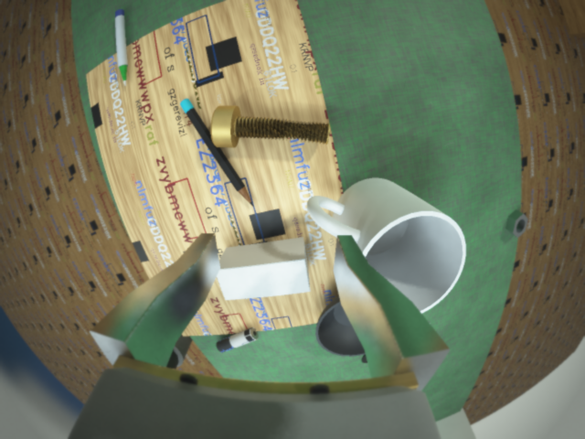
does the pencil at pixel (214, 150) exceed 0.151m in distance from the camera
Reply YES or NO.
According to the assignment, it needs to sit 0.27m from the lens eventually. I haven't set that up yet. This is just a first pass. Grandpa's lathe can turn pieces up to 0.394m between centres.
YES.
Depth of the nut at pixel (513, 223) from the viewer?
~0.236m.
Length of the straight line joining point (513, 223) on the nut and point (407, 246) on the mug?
~0.182m.
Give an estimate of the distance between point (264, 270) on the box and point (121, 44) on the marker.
~0.292m.
